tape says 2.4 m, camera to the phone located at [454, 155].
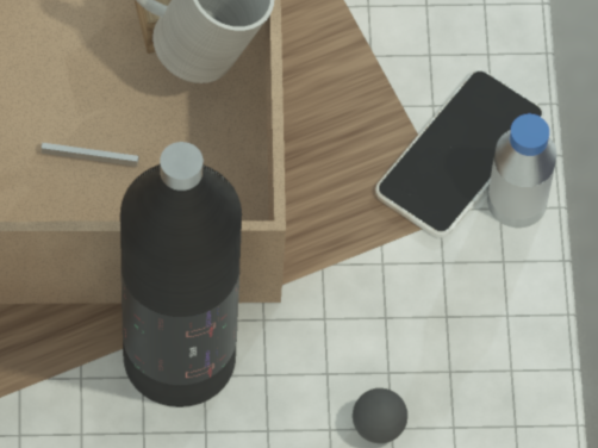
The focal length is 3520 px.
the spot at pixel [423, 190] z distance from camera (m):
2.4
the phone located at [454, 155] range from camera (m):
2.4
